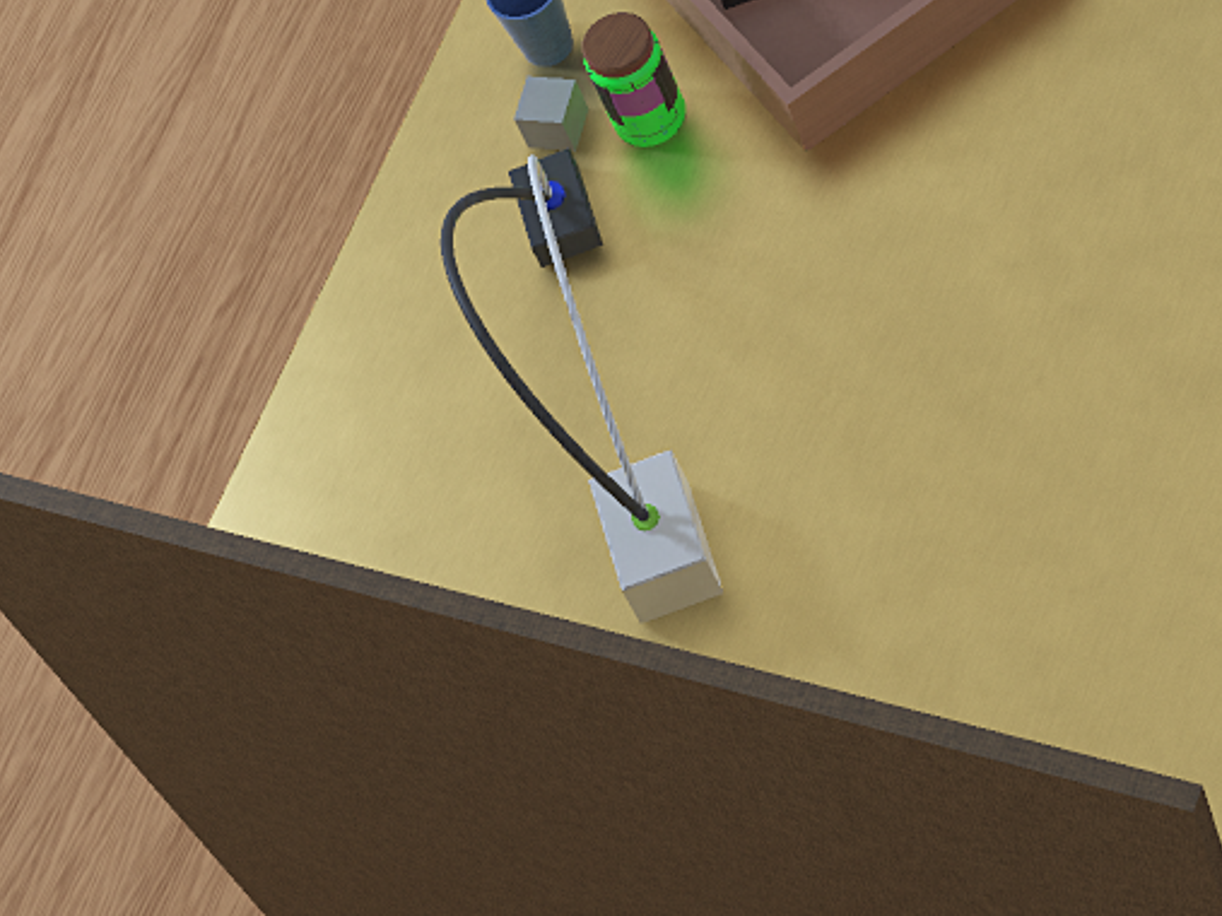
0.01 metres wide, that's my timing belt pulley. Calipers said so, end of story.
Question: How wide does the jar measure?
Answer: Roughly 0.07 metres.

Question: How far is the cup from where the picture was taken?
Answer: Roughly 3.56 metres.

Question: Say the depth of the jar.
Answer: Roughly 3.39 metres.

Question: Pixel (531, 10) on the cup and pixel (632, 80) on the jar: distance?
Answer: Roughly 0.21 metres.

